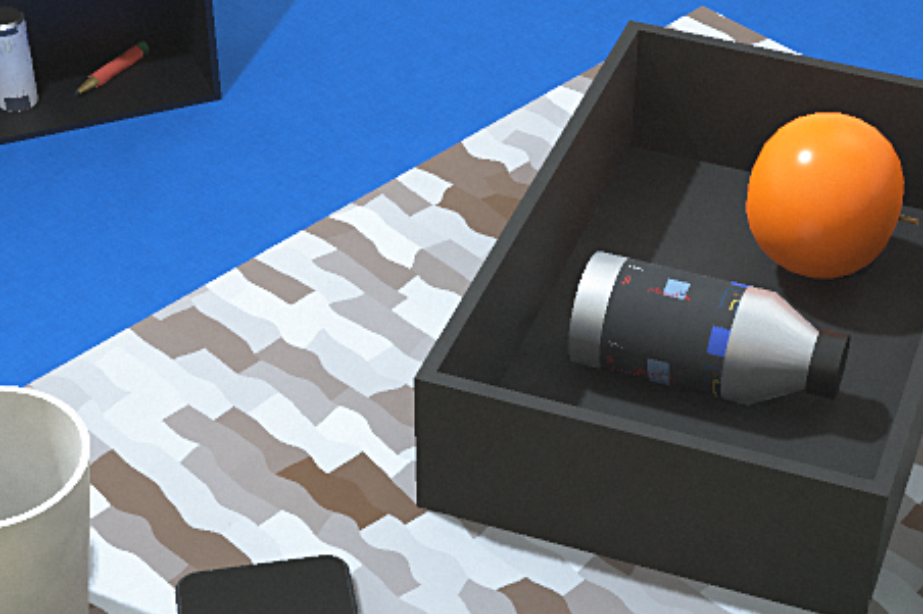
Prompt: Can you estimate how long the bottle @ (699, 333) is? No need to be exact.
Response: 12 centimeters.

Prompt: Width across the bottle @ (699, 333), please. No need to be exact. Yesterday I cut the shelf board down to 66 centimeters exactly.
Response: 5 centimeters.

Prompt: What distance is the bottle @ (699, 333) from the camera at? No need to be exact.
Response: 92 centimeters.

